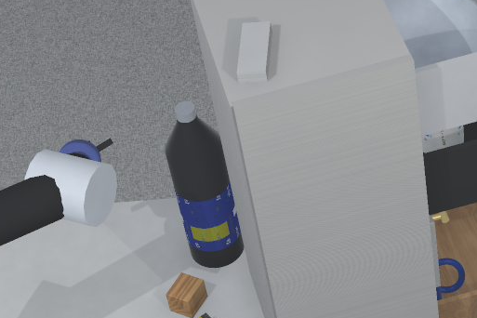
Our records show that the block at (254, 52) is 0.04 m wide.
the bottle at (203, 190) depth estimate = 2.51 m
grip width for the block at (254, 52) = 0.04 m
